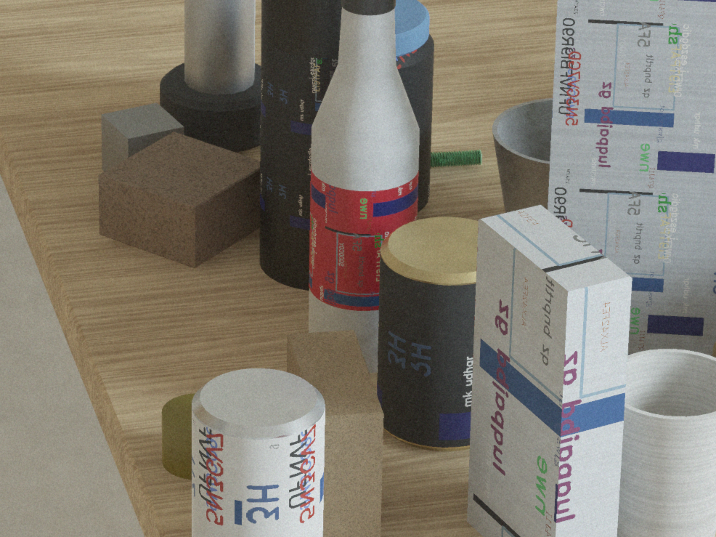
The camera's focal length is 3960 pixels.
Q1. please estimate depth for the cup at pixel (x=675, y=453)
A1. 2.02 metres

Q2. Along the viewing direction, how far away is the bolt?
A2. 2.45 metres

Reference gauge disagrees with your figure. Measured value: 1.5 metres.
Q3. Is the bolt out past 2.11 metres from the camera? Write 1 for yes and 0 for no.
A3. 0

